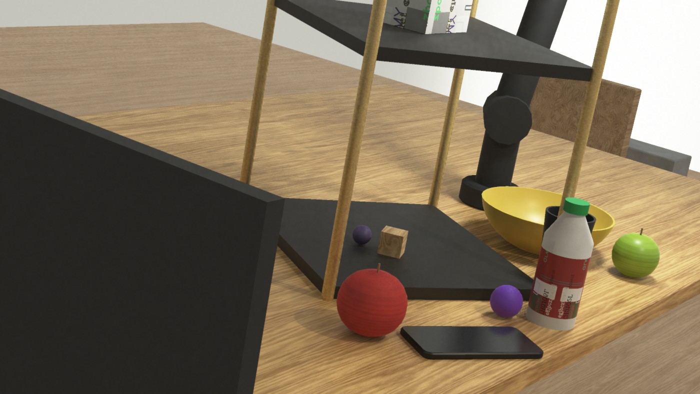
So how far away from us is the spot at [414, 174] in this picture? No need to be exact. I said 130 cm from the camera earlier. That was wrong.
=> Roughly 210 cm
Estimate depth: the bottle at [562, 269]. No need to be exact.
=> Roughly 148 cm
